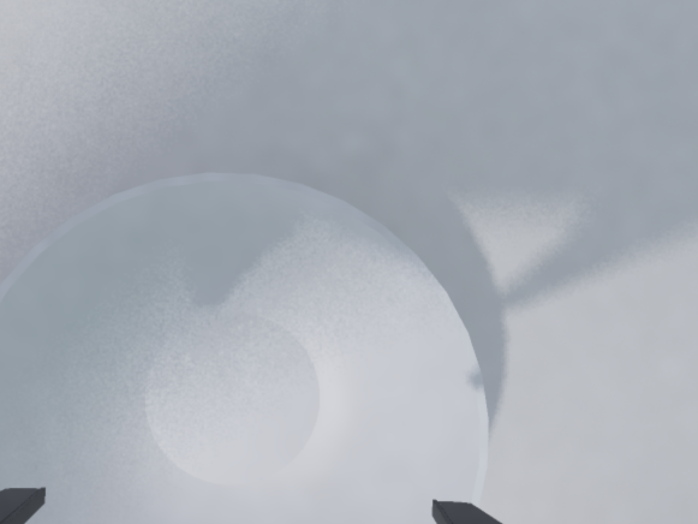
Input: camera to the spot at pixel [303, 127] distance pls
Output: 24.3 centimetres
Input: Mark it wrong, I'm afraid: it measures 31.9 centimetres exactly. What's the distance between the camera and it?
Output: 31.9 centimetres
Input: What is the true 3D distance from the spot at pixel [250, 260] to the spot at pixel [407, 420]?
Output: 12 centimetres
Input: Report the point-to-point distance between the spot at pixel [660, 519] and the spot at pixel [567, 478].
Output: 6.4 centimetres
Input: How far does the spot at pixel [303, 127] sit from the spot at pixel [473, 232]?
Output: 11.9 centimetres
